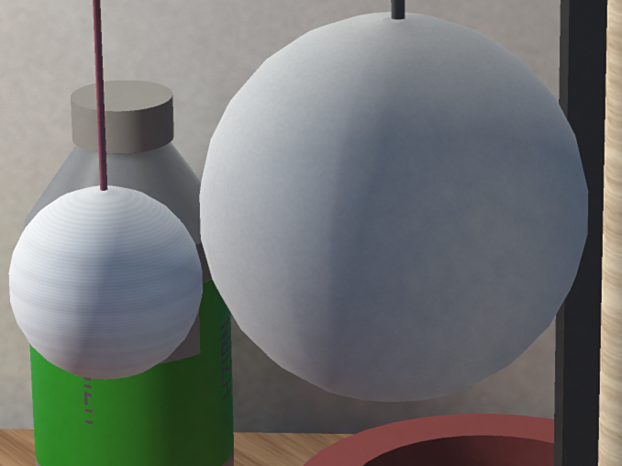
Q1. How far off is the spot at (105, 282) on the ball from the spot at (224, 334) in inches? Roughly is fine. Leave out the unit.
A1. 12

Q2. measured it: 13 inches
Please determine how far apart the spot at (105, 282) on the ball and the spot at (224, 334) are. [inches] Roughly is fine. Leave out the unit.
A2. 13

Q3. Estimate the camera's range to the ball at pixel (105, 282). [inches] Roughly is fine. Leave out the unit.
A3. 26

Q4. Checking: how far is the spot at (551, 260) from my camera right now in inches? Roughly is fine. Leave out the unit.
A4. 22

